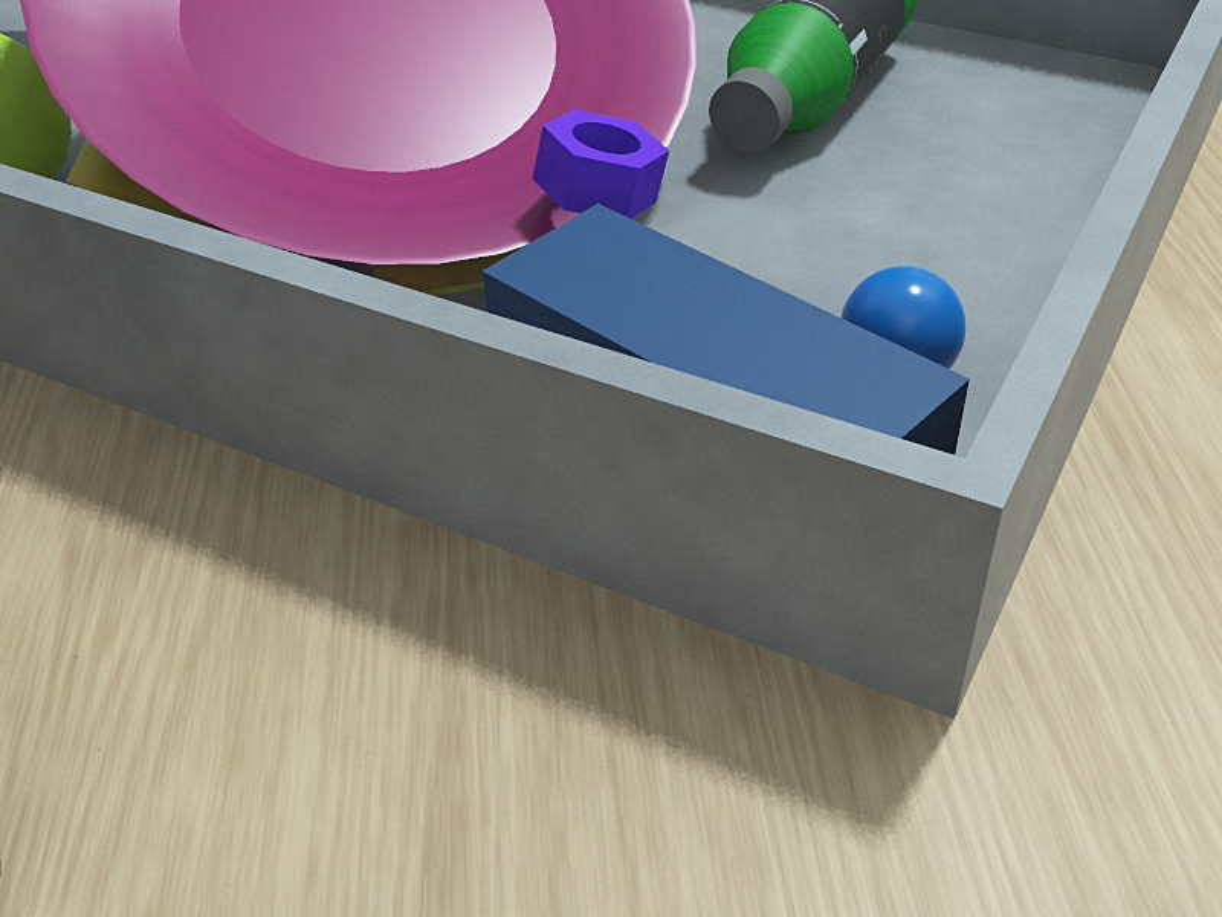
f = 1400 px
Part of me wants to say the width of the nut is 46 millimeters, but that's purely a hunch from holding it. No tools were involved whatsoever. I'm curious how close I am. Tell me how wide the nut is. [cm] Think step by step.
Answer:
Distance from the camera: about 47.7 cm
Endpoints: (538, 153), (661, 178)
Size in the image = sqrt((661 - 538)^2 + (178 - 153)^2) = 126 px
Actual size = distance from the camera * size in the image / focal length = 47.7 * 126 / 1400 = 4.3 cm
